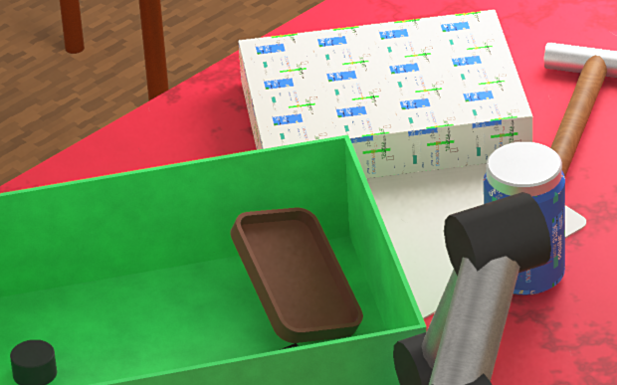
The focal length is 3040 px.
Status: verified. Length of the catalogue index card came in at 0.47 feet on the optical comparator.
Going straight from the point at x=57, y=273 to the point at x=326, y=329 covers 0.9 feet.
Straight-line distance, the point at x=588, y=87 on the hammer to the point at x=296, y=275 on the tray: 1.4 feet.
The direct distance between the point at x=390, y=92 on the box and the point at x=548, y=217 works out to 1 foot.
